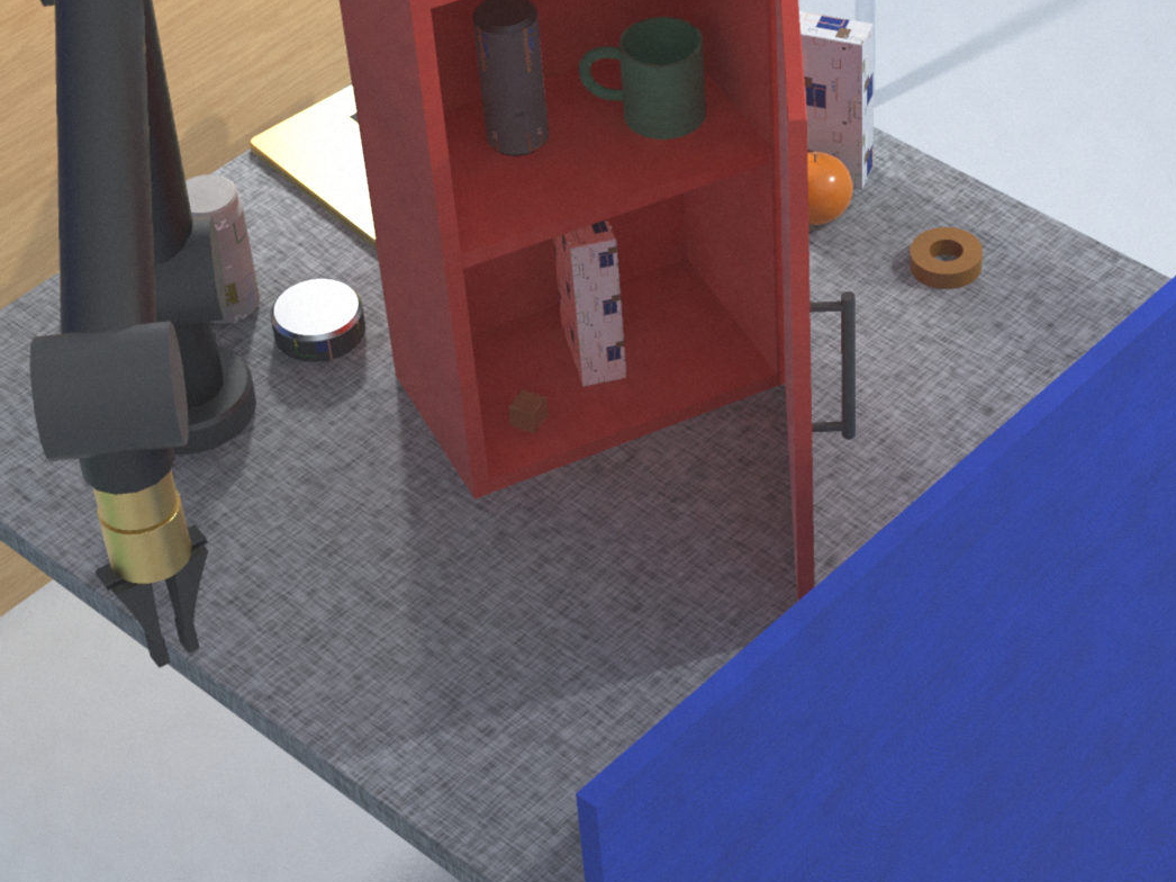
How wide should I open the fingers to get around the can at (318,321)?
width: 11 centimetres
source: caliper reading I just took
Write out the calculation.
Actual size ≈ 11.0 cm (as stated)
There's nothing to calculate: the width is 11.0 cm.
